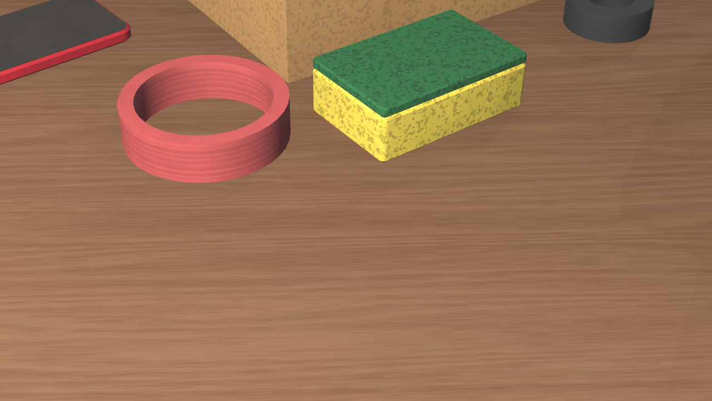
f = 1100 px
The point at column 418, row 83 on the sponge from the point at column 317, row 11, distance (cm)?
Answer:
9 cm.
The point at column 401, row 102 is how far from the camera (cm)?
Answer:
57.7 cm.
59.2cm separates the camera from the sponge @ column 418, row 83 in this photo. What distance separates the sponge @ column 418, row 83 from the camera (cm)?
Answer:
59.2 cm.
